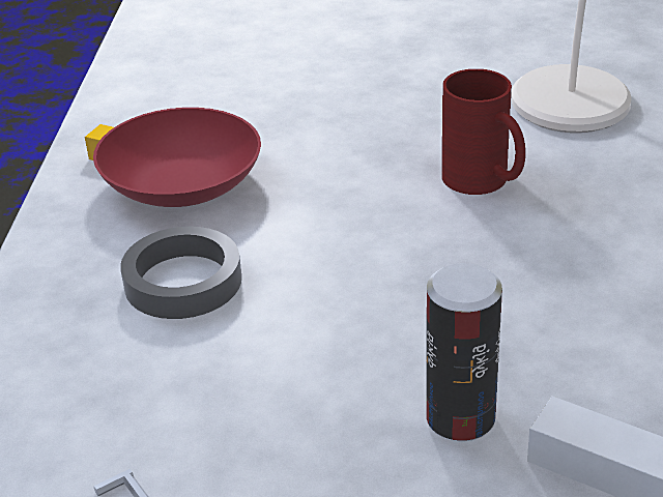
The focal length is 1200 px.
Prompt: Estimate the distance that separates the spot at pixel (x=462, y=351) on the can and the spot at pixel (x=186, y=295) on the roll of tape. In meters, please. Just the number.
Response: 0.278

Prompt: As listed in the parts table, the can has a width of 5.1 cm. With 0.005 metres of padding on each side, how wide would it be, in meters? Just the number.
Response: 0.061

